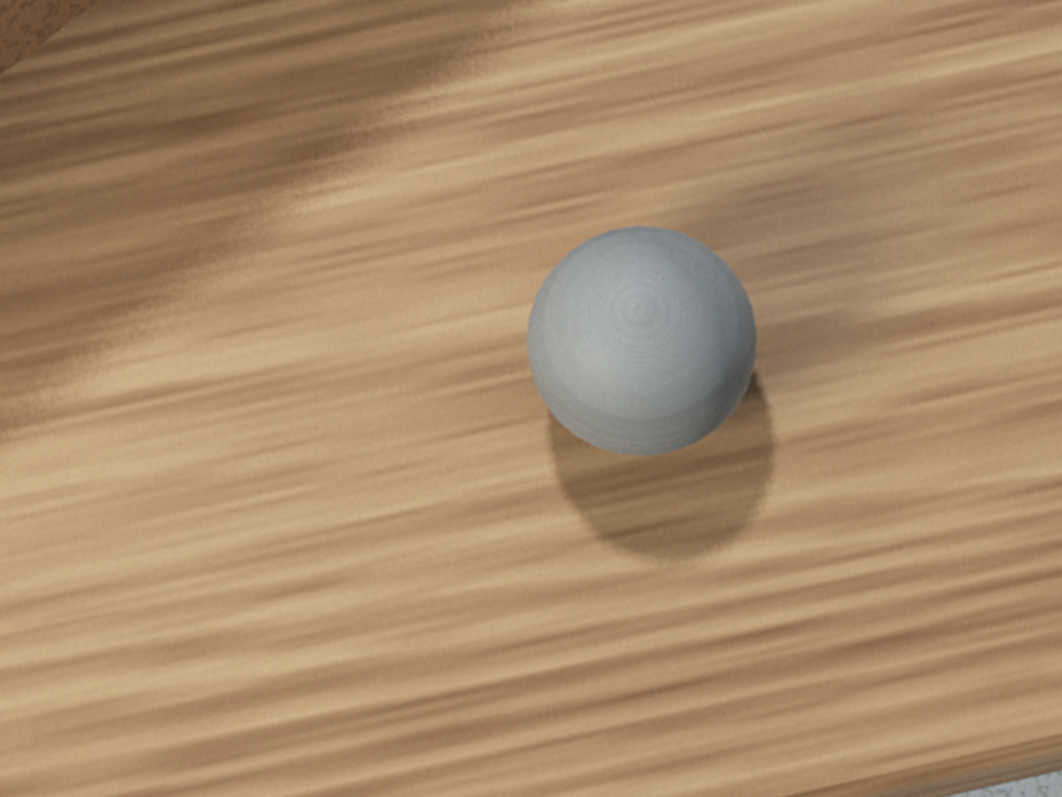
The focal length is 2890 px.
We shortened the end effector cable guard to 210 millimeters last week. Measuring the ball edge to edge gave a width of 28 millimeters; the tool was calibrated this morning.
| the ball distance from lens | 346 millimeters. |
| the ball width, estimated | 28 millimeters. |
